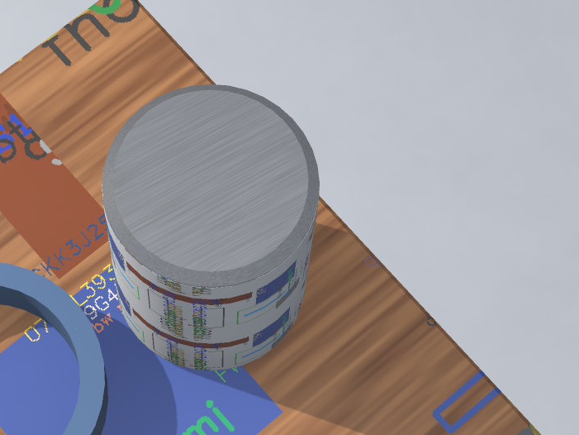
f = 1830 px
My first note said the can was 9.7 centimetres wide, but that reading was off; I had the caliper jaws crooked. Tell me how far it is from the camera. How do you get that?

True size: about 7.0 cm
Edges: (106, 227), (314, 227)
Size in pixels = 314 - 106 = 208 px
Depth = focal length * true size / size in pixels = 1830 * 7.0 / 208 = 61.6 cm
